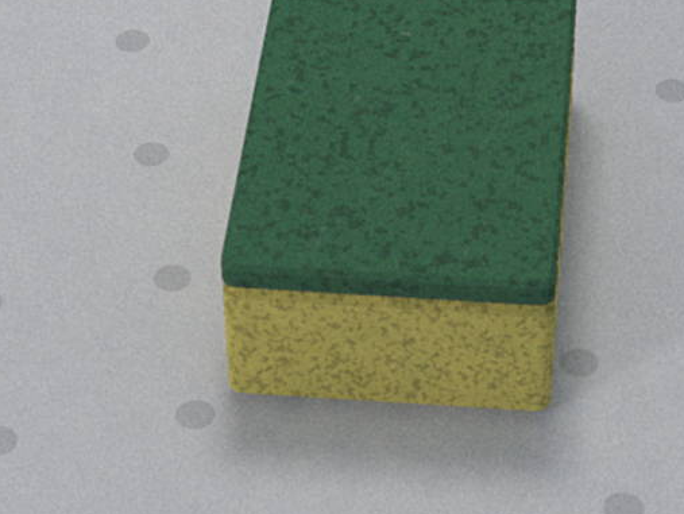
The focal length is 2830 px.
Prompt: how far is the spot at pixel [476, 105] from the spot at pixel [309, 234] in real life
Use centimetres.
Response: 4.6

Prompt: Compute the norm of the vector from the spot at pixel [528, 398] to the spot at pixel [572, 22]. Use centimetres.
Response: 7.9

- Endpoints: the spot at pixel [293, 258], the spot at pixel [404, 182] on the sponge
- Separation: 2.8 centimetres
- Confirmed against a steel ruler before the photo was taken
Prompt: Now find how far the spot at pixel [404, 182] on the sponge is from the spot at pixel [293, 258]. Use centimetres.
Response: 2.8

